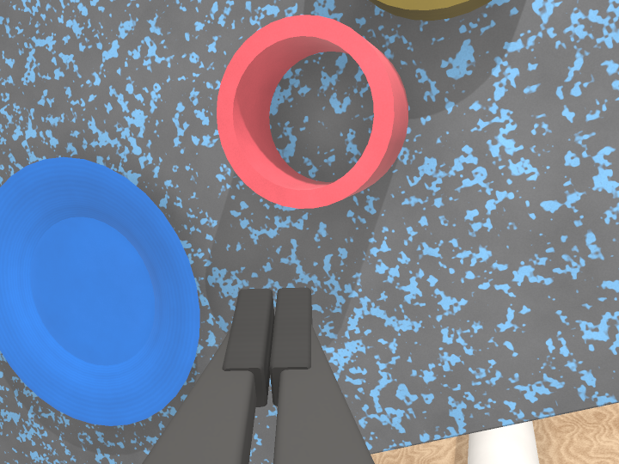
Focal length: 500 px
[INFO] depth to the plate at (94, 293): 37.5 centimeters
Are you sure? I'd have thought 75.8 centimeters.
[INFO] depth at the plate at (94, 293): 37.5 centimeters
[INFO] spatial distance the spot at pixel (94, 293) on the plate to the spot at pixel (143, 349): 5.7 centimeters
